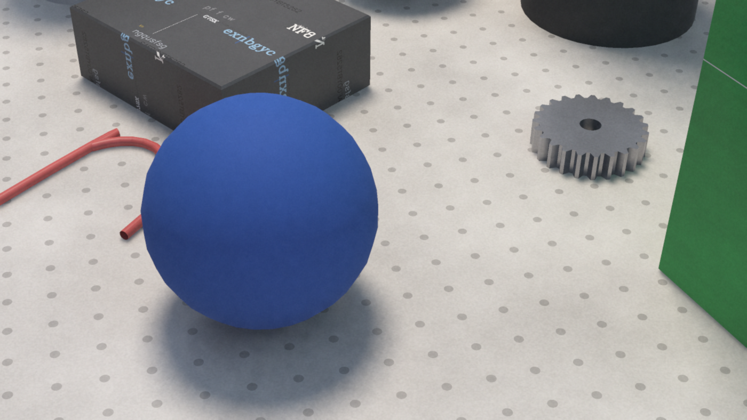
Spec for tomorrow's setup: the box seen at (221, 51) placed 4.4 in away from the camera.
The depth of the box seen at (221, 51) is 15.6 in.
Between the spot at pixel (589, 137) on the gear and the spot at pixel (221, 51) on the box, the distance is 5.2 in.
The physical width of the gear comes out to 1.6 in.
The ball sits 11.3 in from the camera.
